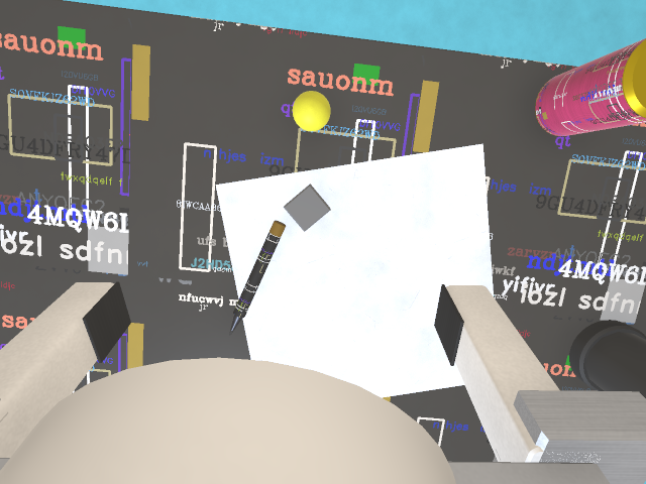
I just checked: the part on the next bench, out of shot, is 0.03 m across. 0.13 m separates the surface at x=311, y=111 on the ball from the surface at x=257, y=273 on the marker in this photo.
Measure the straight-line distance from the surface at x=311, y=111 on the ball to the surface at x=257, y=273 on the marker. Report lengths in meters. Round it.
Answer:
0.13 m.
